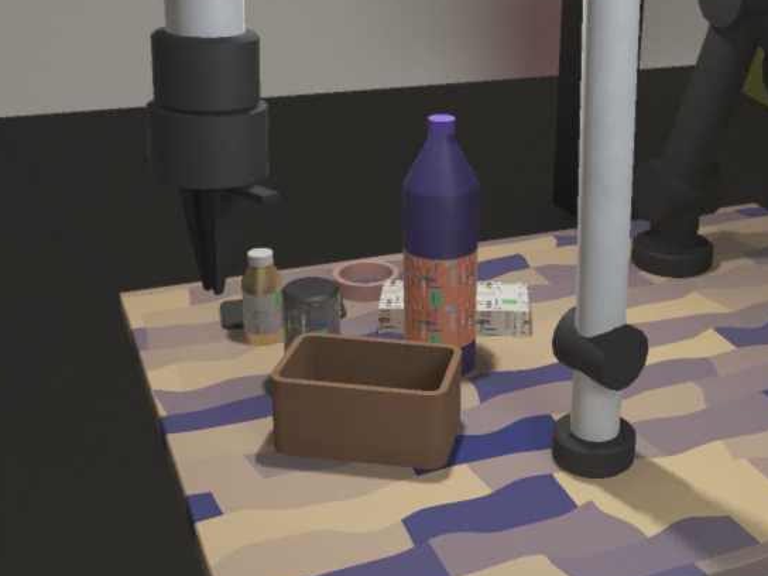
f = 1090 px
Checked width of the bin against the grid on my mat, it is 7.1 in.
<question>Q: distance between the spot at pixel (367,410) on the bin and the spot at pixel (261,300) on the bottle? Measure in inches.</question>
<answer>11.1</answer>
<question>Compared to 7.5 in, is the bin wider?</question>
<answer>no</answer>
